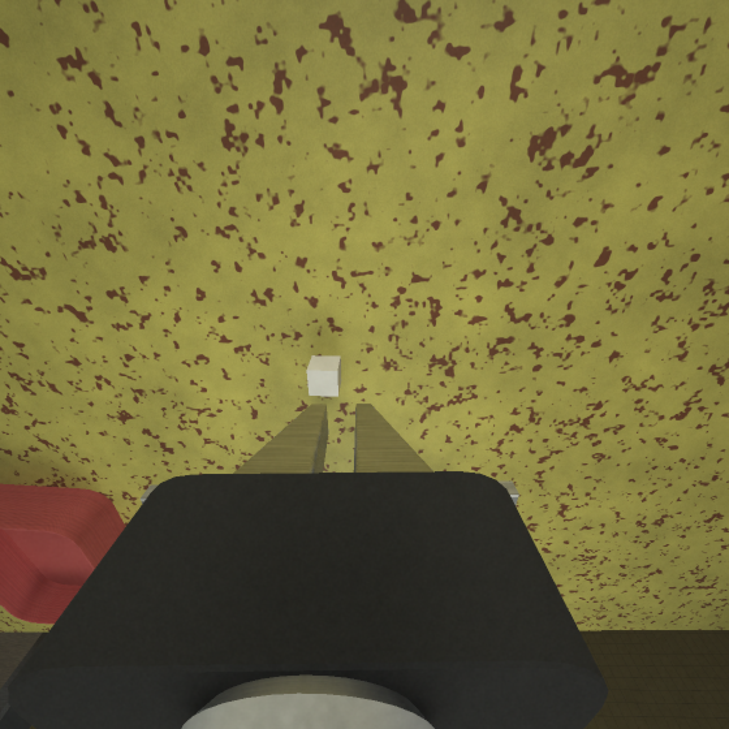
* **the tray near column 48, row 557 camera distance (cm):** 35
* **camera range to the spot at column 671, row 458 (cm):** 25.1
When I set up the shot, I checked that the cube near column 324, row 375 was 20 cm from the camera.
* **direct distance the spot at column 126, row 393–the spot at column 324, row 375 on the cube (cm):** 16
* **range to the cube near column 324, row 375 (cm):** 20
